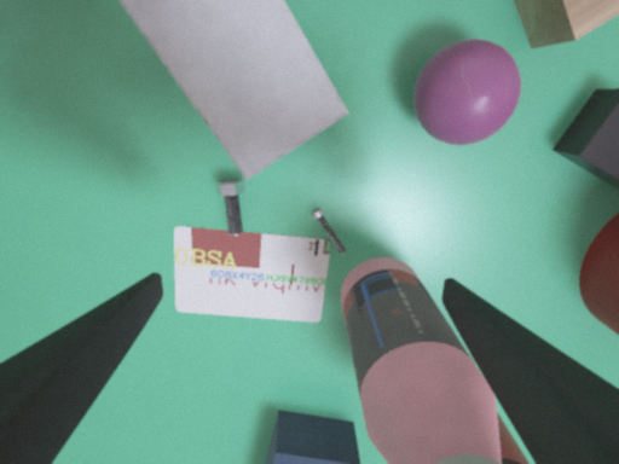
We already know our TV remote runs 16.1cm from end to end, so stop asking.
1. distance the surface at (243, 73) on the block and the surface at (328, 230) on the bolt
9.3cm
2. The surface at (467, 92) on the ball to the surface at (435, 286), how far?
11.6cm
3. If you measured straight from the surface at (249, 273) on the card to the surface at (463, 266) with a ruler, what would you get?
12.3cm
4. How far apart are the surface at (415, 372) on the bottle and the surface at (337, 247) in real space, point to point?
8.9cm
